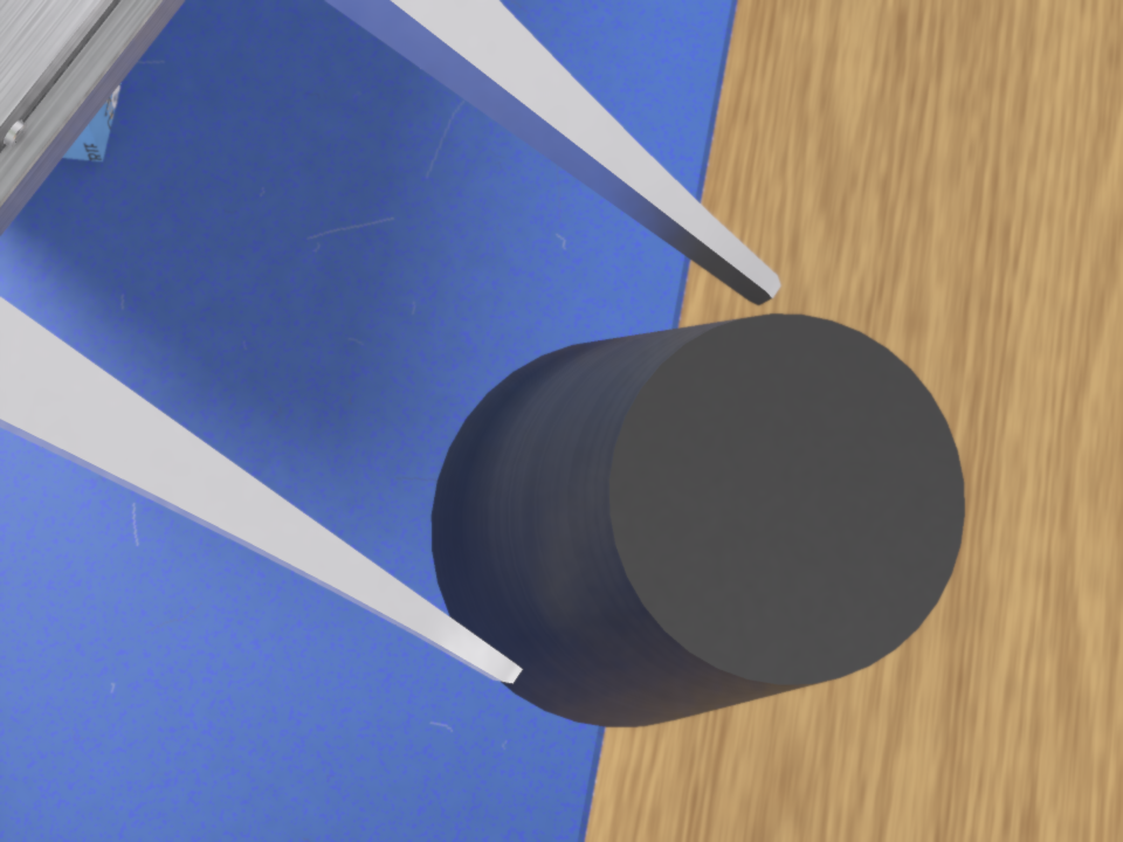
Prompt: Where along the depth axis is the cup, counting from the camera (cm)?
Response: 29.4 cm

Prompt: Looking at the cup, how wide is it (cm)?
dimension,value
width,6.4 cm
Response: 6.4 cm

